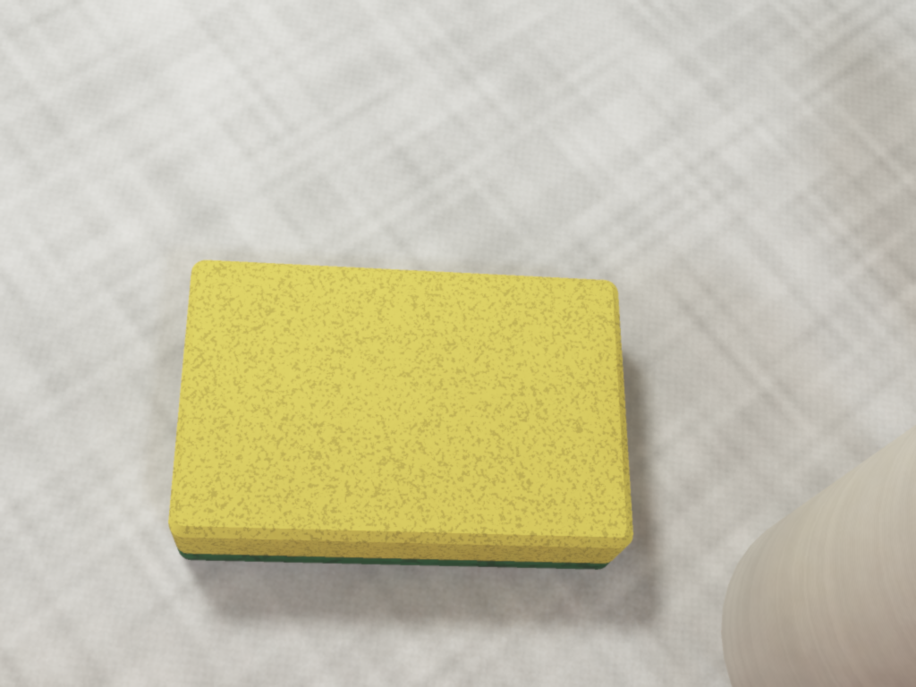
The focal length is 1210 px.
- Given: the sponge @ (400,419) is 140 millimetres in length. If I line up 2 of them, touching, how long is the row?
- 280 millimetres
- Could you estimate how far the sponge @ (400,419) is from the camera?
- 379 millimetres
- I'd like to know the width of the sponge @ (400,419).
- 95 millimetres
